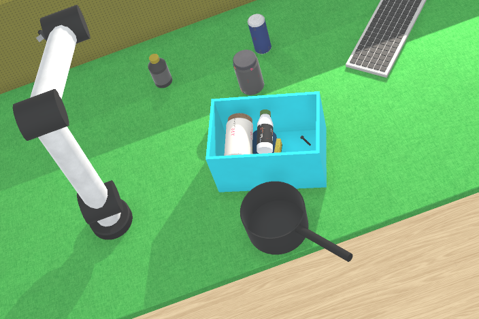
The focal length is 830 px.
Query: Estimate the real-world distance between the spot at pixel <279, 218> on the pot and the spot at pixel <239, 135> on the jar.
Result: Approximately 0.25 meters.
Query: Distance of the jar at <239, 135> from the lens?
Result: Approximately 2.25 meters.
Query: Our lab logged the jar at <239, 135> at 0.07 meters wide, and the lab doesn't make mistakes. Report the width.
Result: 0.07 meters.
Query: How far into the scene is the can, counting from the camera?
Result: Approximately 2.41 meters.
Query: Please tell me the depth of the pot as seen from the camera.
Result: Approximately 2.14 meters.
